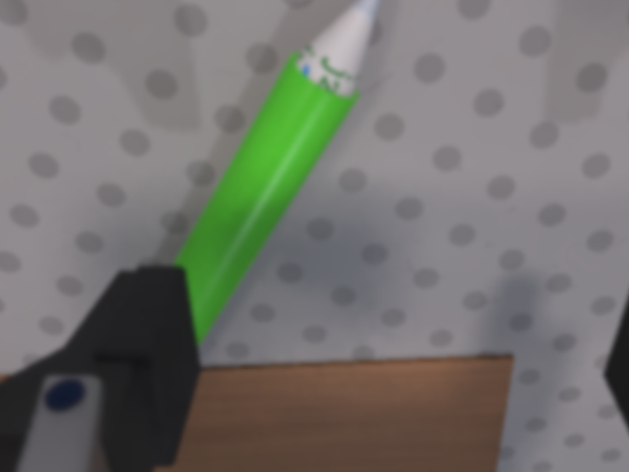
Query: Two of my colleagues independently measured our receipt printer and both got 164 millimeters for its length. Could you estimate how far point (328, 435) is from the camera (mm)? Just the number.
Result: 179
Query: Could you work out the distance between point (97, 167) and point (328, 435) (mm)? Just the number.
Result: 101
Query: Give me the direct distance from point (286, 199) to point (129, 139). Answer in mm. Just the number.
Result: 37
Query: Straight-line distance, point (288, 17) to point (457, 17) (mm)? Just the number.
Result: 32
